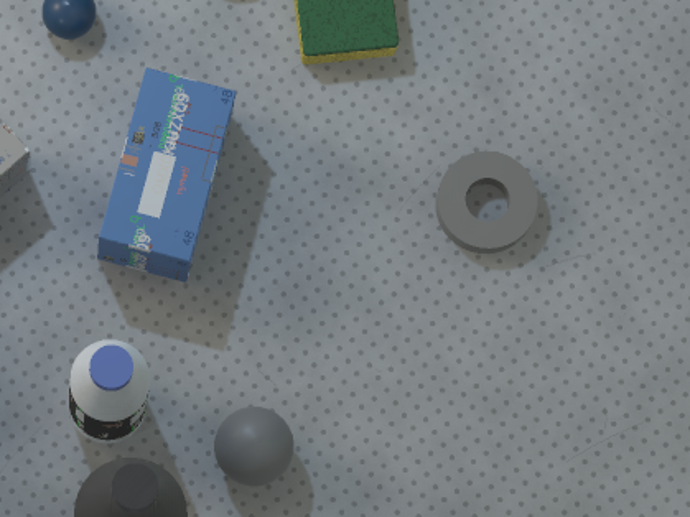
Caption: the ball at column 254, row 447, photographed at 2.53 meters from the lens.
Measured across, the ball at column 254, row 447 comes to 0.05 meters.
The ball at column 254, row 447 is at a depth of 2.53 meters.
